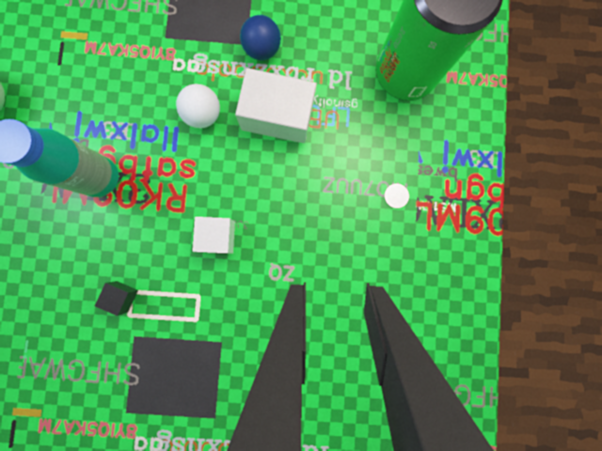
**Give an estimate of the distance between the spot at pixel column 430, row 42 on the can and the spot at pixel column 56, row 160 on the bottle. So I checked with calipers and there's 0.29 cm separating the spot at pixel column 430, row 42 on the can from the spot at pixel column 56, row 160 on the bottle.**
About 0.294m, going by the photo. Is 0.29 cm a typo?

